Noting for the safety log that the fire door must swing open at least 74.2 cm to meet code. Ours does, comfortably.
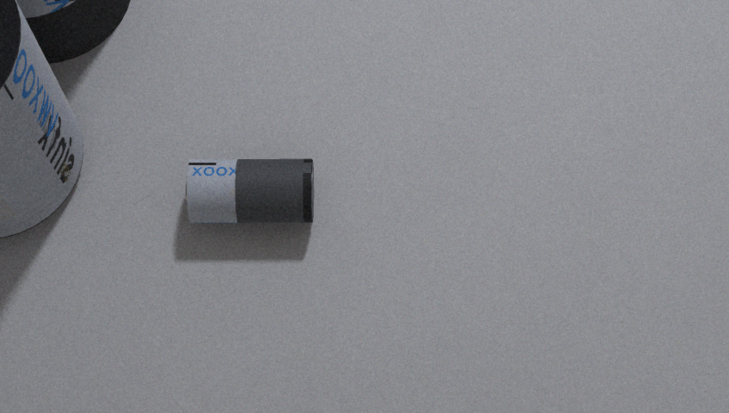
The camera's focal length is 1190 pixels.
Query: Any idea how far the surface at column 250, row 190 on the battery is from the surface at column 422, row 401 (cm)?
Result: Roughly 10.7 cm
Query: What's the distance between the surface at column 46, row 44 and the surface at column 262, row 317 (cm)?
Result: Roughly 14.8 cm
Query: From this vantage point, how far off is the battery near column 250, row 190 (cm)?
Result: Roughly 47.3 cm
